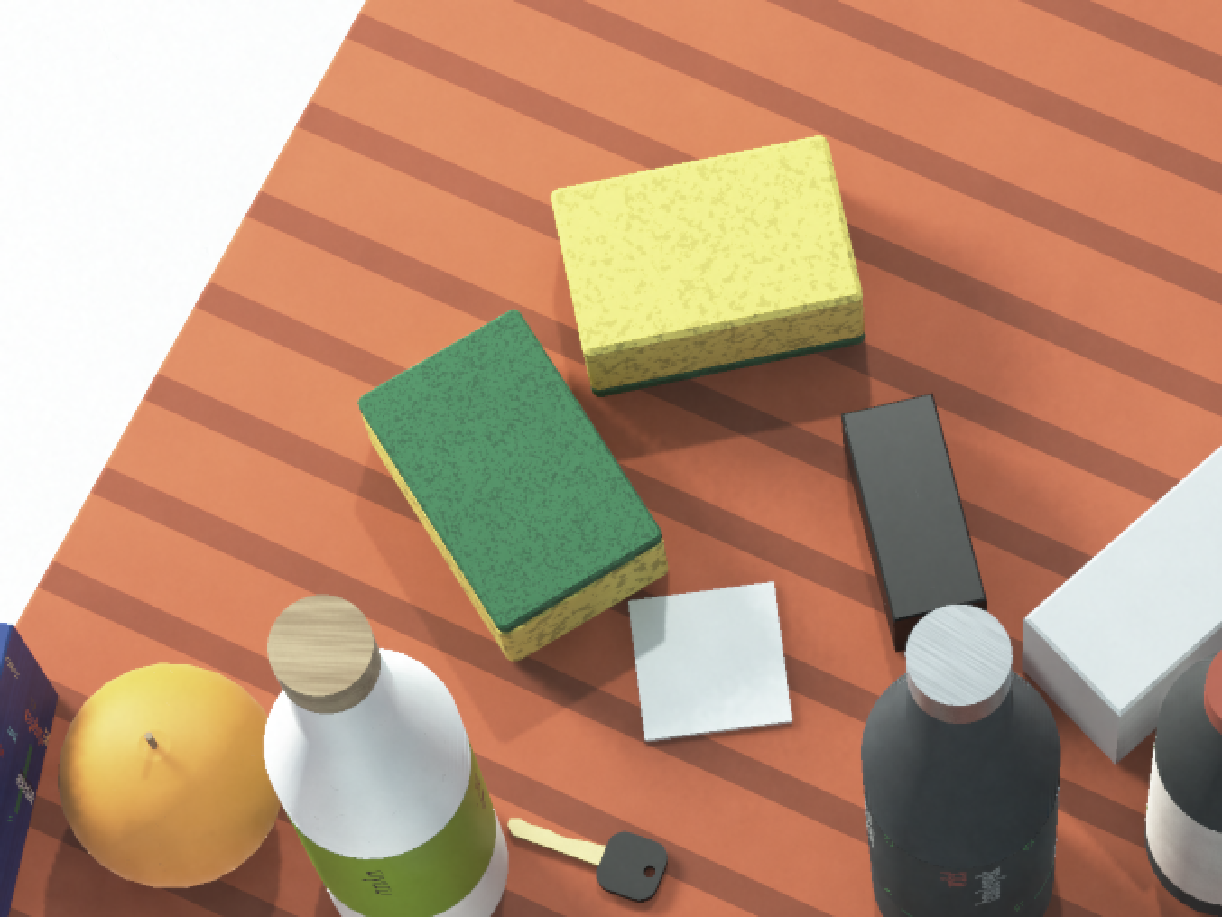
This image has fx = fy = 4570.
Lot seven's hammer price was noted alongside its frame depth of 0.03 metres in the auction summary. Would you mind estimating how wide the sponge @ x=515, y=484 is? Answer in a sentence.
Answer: It's about 0.06 metres across.
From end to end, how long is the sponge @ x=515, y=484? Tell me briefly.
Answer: Maybe 0.1 metres.
